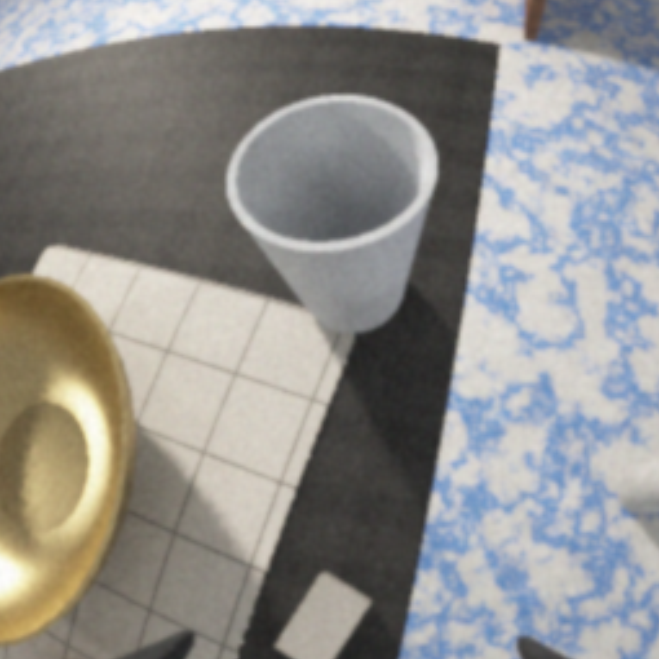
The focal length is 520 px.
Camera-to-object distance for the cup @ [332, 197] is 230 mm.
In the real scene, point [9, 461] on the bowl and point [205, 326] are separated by 136 mm, point to point.
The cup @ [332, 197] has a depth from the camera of 230 mm.
